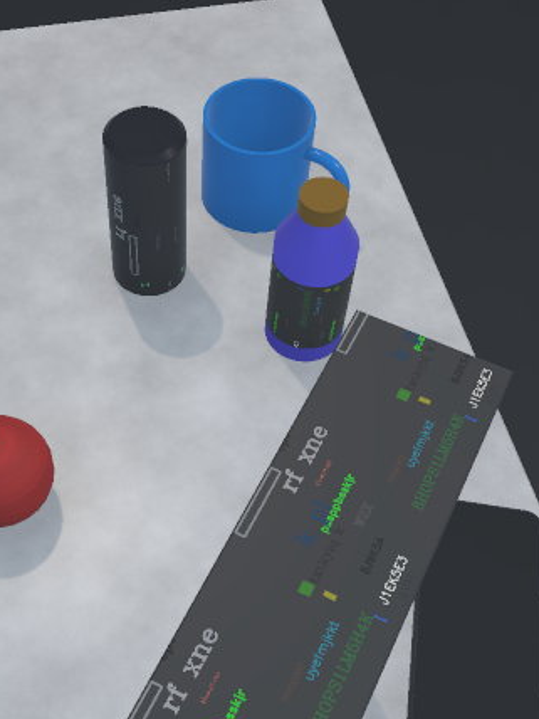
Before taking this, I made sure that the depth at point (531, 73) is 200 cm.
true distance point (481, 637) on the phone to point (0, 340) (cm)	37.5
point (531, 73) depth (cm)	200
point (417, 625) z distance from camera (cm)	63.4
